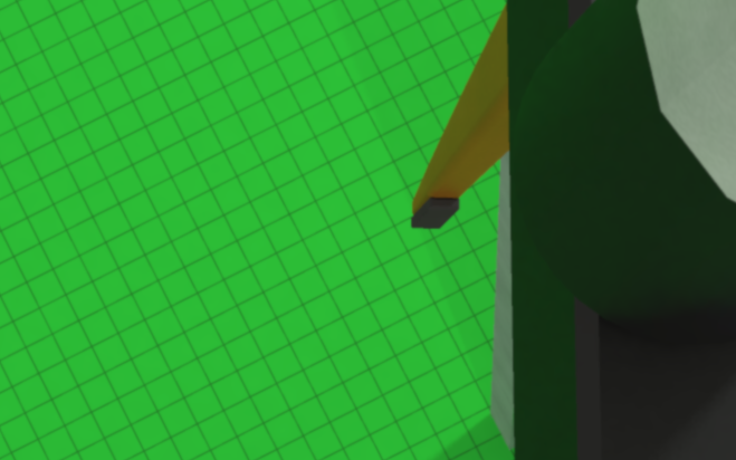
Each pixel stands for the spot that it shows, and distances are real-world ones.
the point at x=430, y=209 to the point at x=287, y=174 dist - 1020 mm
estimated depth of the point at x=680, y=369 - 406 mm
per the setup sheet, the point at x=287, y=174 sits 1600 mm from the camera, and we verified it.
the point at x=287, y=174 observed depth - 1600 mm
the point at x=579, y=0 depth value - 420 mm
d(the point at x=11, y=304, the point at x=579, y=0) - 1192 mm
